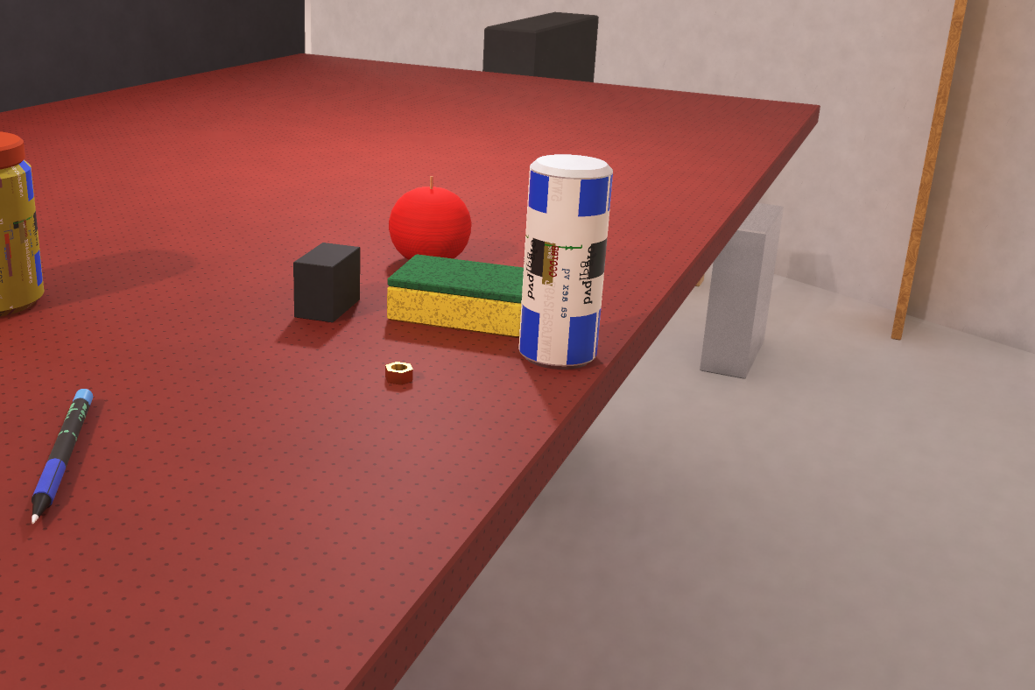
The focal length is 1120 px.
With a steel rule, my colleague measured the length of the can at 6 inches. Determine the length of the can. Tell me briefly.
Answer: 6 inches.
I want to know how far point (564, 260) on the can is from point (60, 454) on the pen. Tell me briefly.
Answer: It comes to 14 inches.
